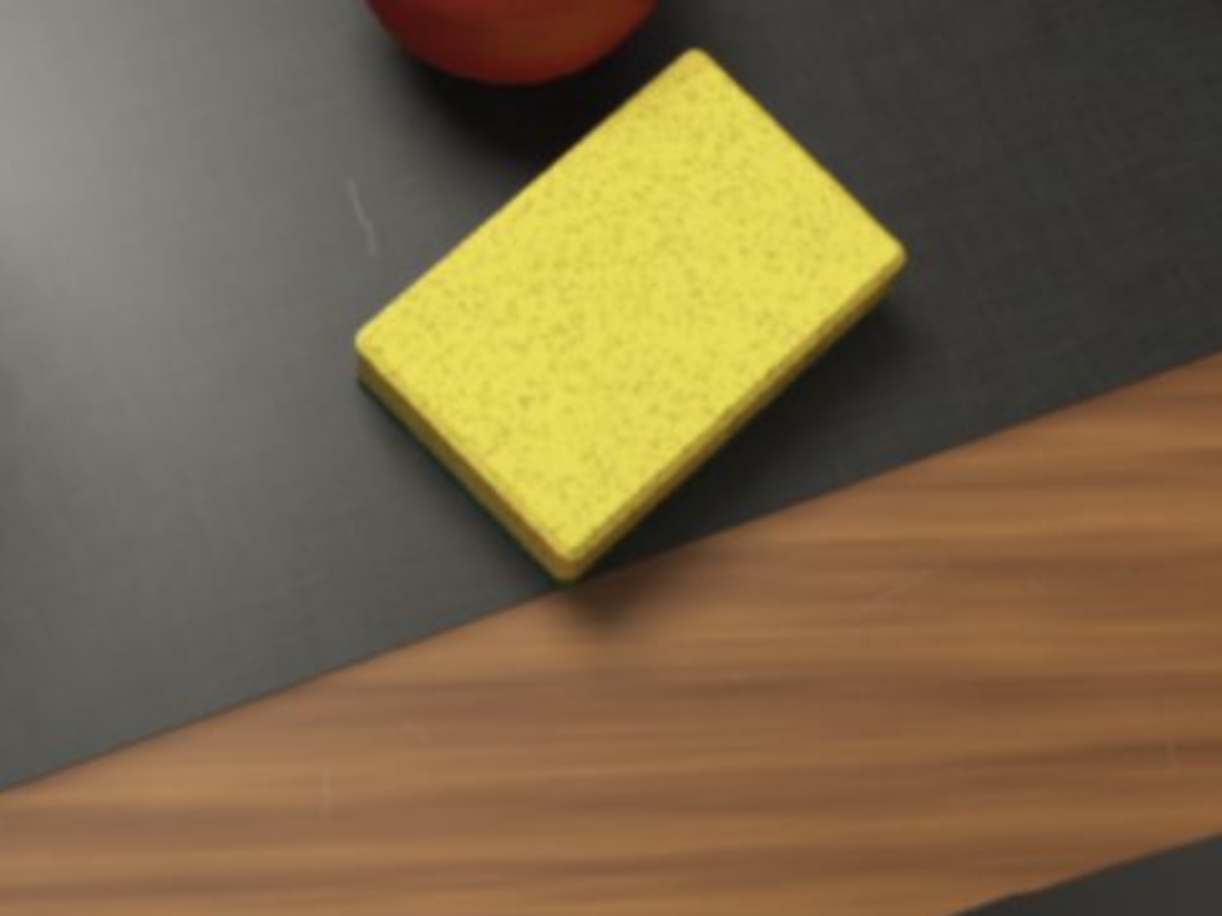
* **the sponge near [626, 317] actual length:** 0.096 m
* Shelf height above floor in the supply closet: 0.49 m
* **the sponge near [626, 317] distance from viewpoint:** 0.488 m
